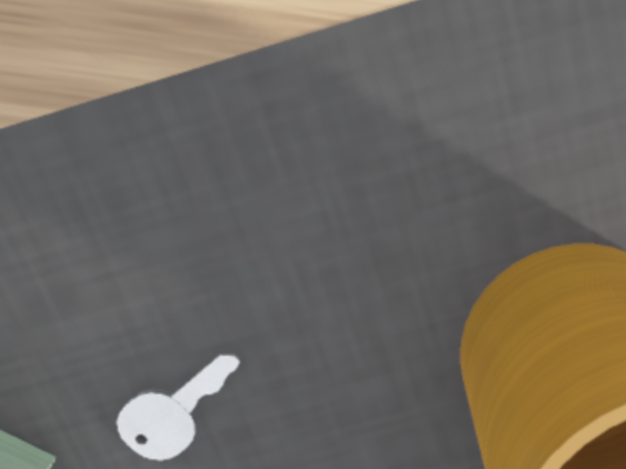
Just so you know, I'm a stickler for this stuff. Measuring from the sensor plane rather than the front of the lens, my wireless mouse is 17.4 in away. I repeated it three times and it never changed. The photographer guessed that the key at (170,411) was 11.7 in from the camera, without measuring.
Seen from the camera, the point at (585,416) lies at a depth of 5.1 in.
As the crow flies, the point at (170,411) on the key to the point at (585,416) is 5.5 in.
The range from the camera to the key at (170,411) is 9.1 in.
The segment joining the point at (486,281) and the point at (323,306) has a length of 1.9 in.
